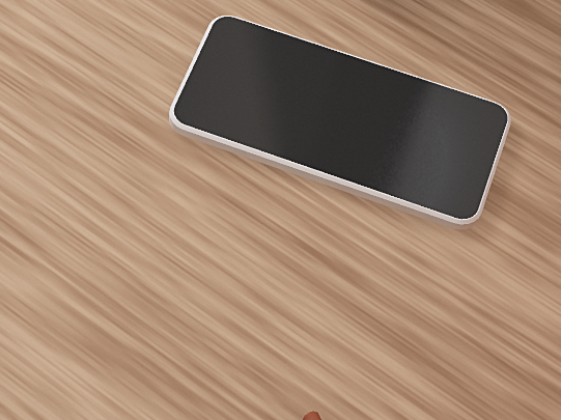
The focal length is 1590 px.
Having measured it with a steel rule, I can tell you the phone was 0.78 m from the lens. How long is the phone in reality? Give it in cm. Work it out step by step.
Depth ~ 78.0 cm (from the question)
Endpoints: (188, 70), (494, 172)
Size in pixels = sqrt((494 - 188)**2 + (172 - 70)**2) = 323 px
Physical size = depth * size in pixels / focal length = 78.0 * 323 / 1590 = 15.8 cm
